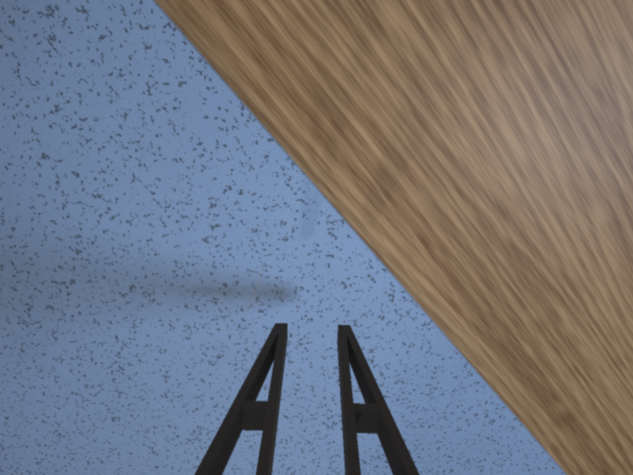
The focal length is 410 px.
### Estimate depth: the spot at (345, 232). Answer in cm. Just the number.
11.8

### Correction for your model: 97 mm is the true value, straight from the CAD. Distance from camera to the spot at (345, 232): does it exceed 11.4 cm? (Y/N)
N

